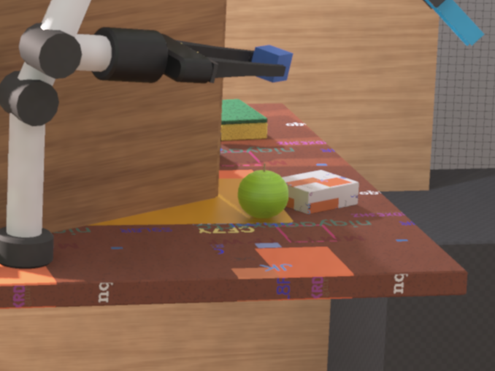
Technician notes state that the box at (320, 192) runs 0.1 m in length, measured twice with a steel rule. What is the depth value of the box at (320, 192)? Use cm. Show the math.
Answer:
Physical size = 10.0 cm (given)
Endpoints: (288, 197), (358, 183)
Size in the image = √((358 - 288)² + (197 - 183)²) = 71 px
Focal length ≈ 3210 px
Depth = focal length · physical size / size in the image = 3210 · 10.0 / 71 = 452.1 cm
